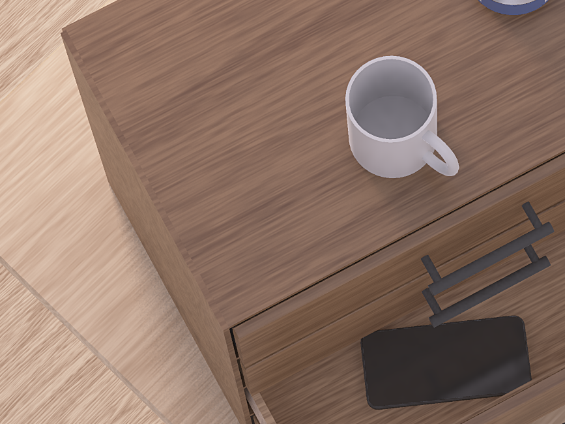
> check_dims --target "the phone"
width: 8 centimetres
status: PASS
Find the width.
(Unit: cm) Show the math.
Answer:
True size = 8.0 cm (your figure)
So the width is 8.0 cm.
